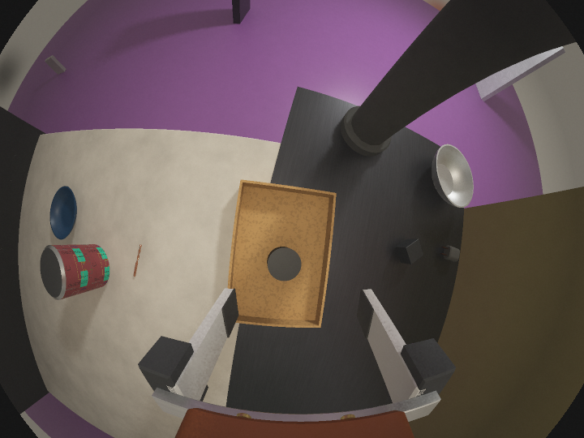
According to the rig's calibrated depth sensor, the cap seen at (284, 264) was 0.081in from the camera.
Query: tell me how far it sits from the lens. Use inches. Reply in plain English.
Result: Roughly 10in. The 0.081in figure must have the wrong number or unit.
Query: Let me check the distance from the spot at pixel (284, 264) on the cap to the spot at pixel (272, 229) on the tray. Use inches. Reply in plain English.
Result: I get 2.1in.
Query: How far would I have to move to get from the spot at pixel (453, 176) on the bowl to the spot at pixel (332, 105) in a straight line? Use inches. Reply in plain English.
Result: I get 11.5in.
